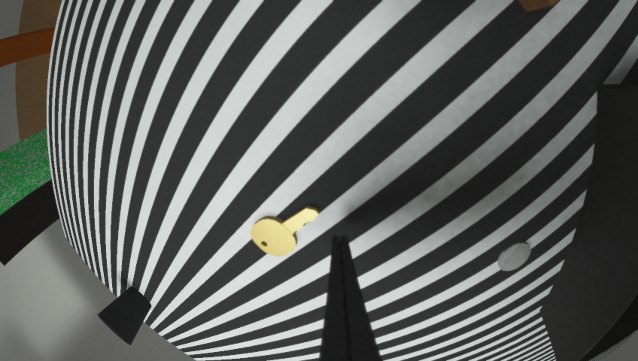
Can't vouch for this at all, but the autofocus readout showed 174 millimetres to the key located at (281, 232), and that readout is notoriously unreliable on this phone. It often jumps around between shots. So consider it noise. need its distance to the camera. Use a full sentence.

The key located at (281, 232) sits 128 millimetres from the camera.

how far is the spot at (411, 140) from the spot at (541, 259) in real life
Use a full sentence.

The straight-line distance between the spot at (541, 259) and the spot at (411, 140) is 124 millimetres.

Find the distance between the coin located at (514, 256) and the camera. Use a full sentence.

The camera is separated from the coin located at (514, 256) by 105 millimetres.

